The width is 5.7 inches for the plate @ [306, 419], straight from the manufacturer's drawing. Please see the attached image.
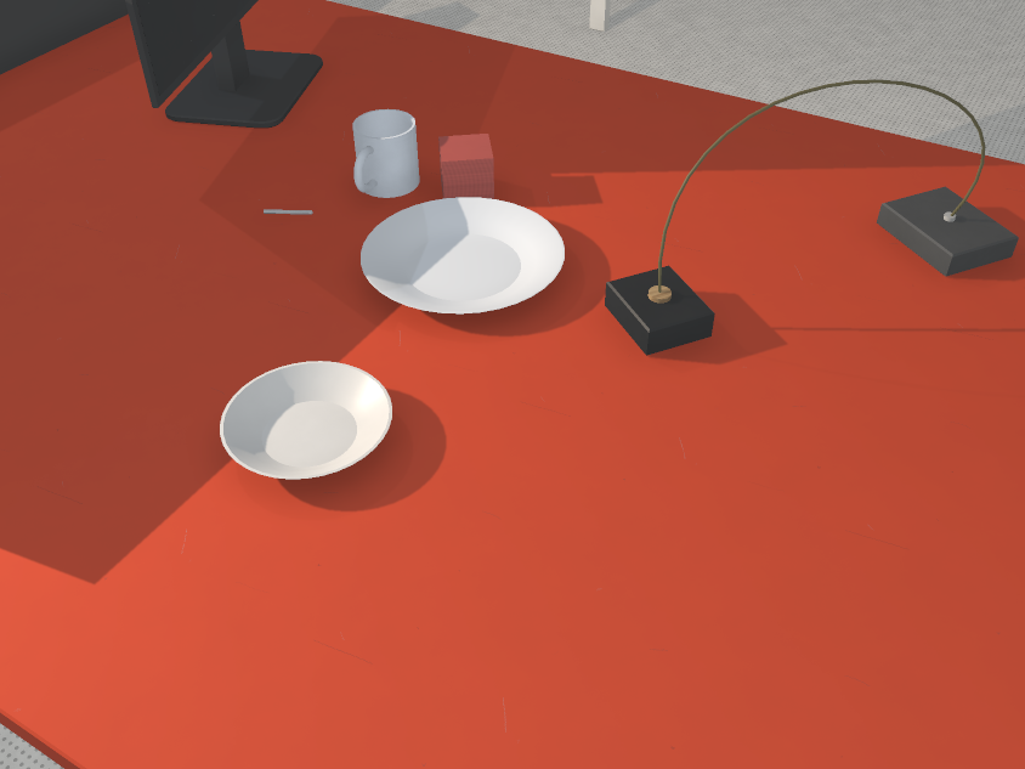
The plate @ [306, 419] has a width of 5.7 inches.
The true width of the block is 2.2 inches.
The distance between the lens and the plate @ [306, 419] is 35.5 inches.
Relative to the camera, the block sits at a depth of 44.6 inches.
